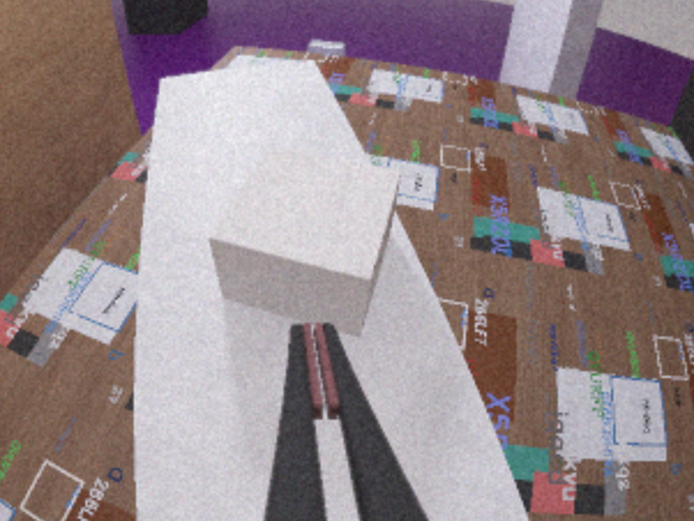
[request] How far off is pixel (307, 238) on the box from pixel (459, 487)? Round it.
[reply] 19 centimeters
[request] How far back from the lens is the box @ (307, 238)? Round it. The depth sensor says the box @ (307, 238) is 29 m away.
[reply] It looks closer to 29 centimeters, so I'd double-check that 29 m.
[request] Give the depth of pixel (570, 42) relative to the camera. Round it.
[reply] 96 centimeters
